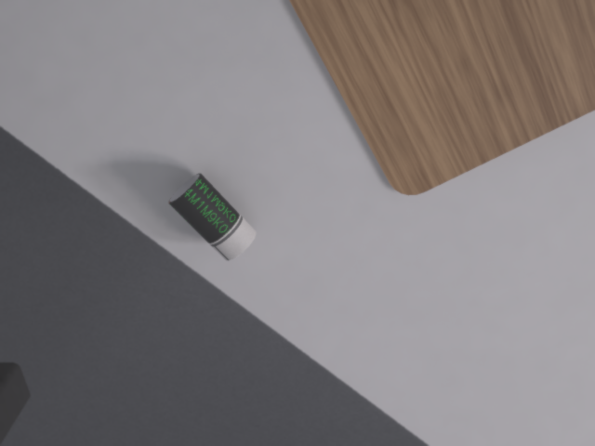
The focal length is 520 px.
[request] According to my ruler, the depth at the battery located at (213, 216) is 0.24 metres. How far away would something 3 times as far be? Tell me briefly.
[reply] Going by the figure you gave, it's 0.72 metres.
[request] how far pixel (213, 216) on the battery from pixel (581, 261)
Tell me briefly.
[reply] I get 0.19 metres.
